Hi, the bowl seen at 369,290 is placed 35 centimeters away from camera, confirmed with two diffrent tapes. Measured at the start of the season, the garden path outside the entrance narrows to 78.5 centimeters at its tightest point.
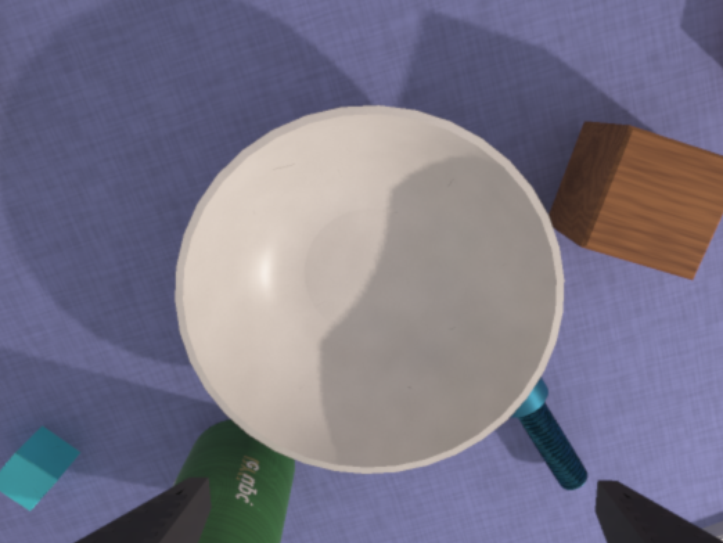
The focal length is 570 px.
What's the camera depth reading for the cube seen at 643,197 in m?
0.273 m
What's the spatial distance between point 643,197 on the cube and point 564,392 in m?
0.154 m
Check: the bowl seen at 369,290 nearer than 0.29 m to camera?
No
